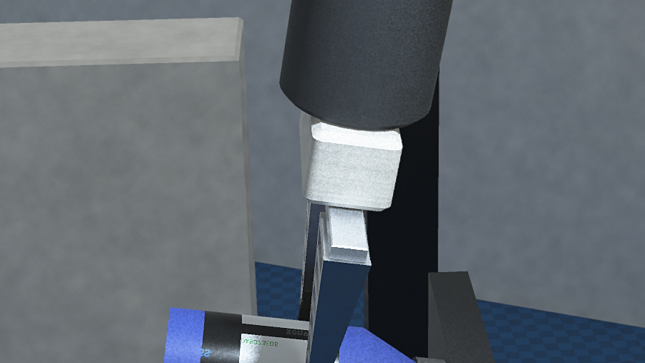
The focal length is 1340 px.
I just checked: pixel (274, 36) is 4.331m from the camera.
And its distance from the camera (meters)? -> 4.331m
